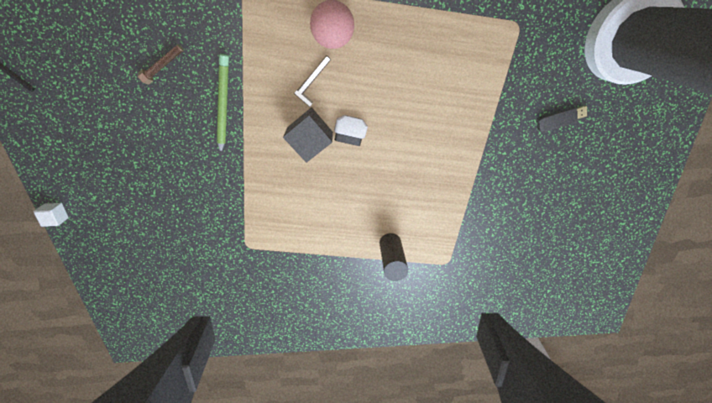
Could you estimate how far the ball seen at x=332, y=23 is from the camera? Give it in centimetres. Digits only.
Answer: 34.2
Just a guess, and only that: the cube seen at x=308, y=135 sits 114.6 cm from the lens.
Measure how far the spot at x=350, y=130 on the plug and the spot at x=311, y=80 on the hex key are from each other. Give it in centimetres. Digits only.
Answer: 6.9
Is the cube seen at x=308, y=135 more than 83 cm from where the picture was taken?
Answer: no
